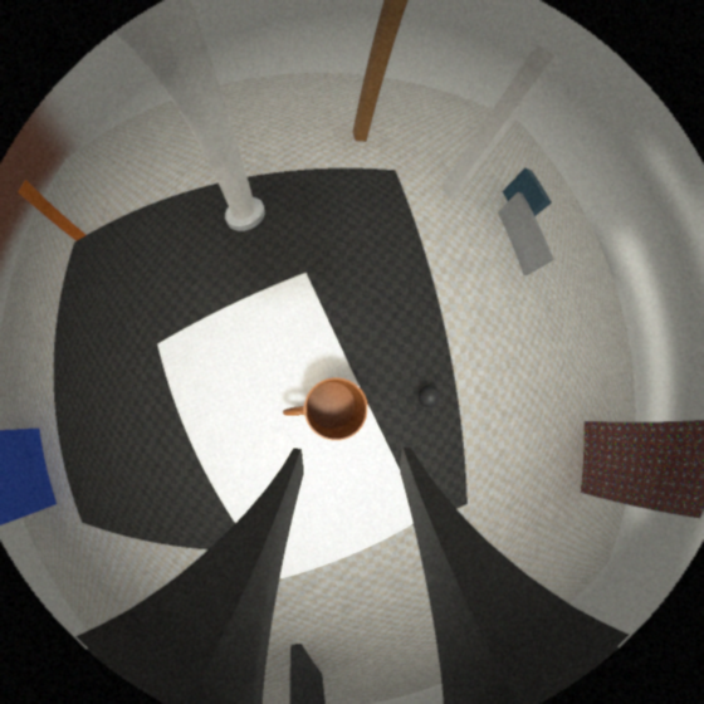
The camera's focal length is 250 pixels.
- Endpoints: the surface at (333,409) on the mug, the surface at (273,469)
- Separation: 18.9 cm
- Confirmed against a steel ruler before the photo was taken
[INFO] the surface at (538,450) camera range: 177.3 cm
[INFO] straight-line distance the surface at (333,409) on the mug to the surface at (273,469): 18.9 cm
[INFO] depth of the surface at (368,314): 56 cm
